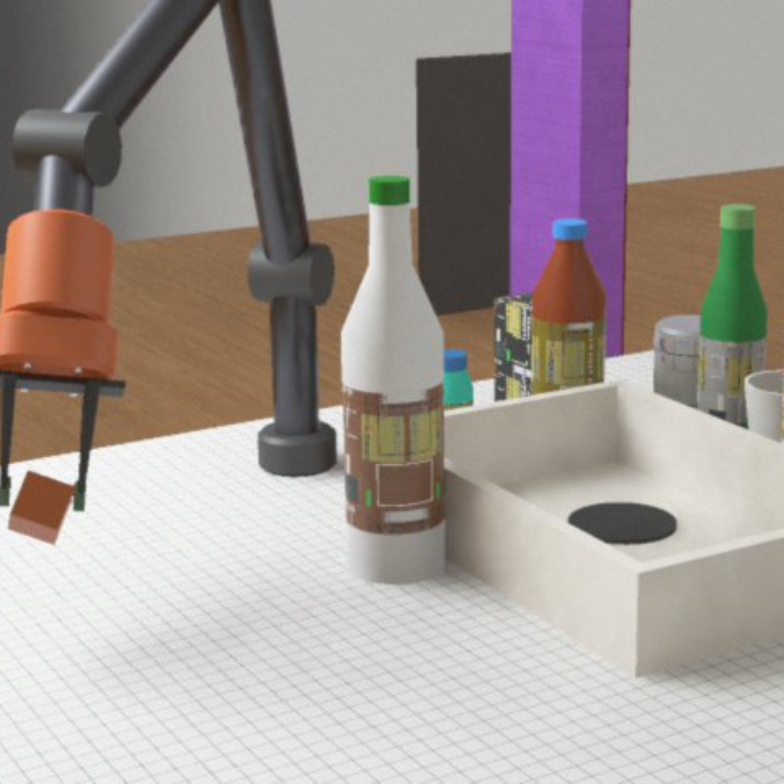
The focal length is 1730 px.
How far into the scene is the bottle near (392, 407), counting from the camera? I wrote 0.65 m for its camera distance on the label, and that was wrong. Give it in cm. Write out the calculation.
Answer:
Physical size ≈ 30.4 cm
Opposite edges: (391, 177), (394, 583)
Size in the image = sqrt((394 - 391)^2 + (583 - 177)^2) = 406 px
Depth = focal length * physical size / size in the image = 1730 * 30.4 / 406 = 129.5 cm
